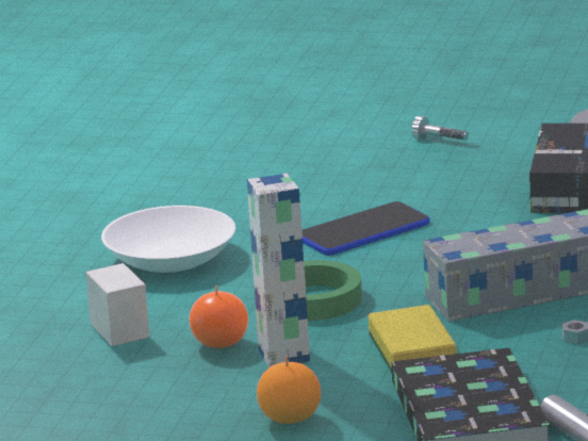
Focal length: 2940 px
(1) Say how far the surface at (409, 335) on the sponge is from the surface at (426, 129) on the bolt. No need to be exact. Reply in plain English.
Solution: 2 ft or so.
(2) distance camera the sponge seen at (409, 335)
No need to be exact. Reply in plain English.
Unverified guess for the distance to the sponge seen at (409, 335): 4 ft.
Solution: About 10 ft.
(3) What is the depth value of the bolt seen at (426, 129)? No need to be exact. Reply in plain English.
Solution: The depth is 12 ft.
